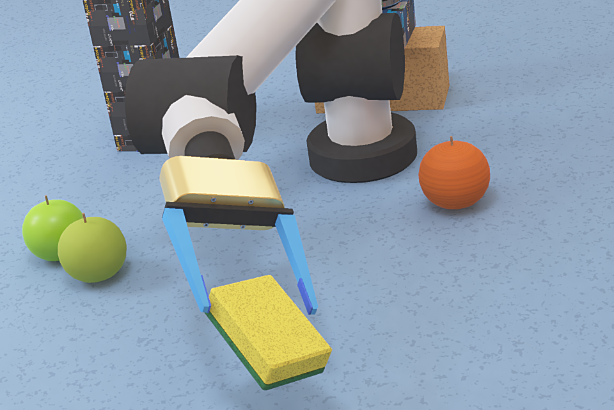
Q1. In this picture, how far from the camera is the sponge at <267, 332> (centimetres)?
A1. approx. 87.6 cm

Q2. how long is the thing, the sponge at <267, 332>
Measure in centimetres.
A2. approx. 9.4 cm

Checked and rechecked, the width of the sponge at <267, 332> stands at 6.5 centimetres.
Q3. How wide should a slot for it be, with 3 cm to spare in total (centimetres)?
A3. 9.5 cm

